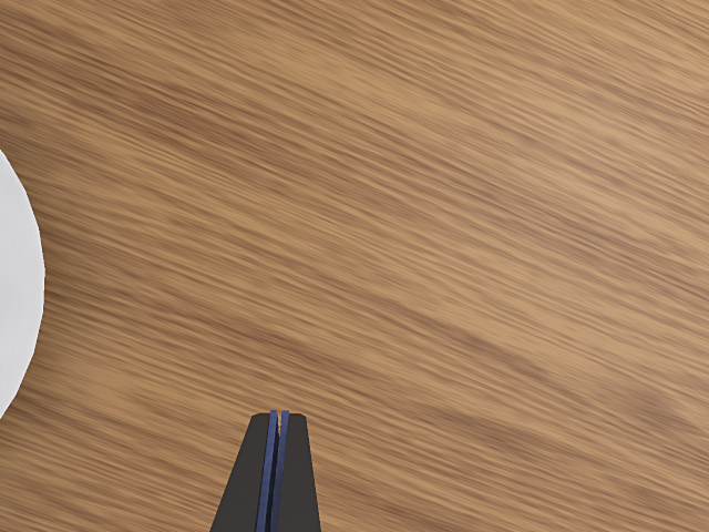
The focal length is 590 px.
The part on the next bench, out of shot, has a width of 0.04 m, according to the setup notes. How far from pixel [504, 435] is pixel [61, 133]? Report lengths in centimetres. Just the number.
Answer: 23.7
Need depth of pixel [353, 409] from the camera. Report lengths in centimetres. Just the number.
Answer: 26
